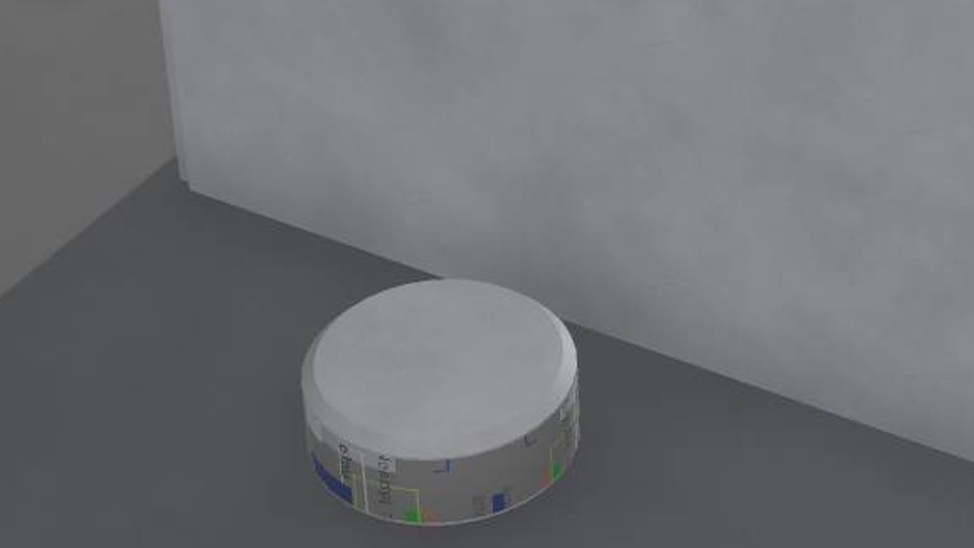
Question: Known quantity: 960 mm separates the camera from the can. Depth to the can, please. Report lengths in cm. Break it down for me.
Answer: Depth ≈ 96.0 cm, as given
So the depth is 96.0 cm.
